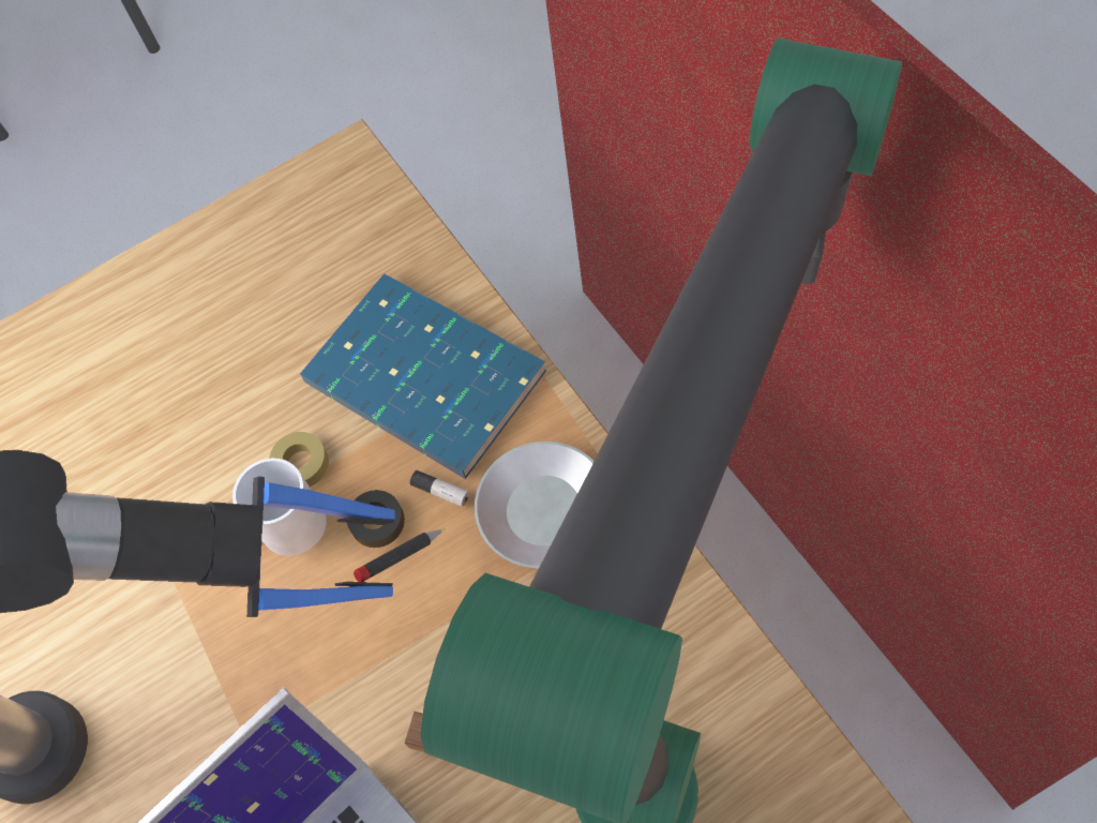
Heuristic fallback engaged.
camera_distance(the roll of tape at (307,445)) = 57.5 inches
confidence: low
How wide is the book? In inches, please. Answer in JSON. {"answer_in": 6.4}
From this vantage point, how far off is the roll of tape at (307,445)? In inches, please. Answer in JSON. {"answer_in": 52.1}
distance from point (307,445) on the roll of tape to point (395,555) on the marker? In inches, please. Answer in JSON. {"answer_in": 14}
